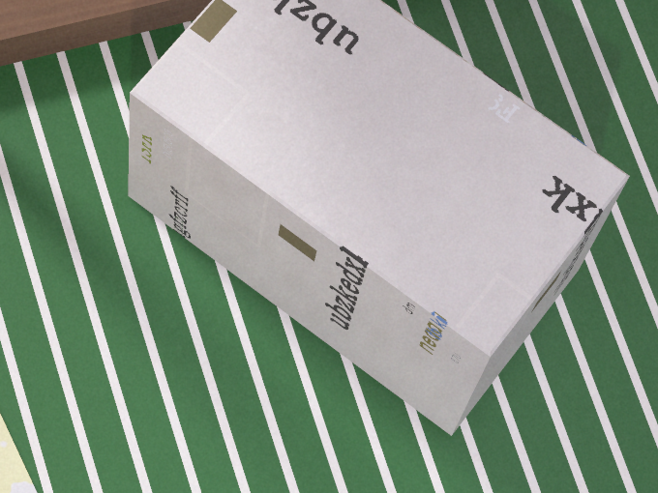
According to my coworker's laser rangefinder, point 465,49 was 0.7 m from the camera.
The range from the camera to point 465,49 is 0.7 m.
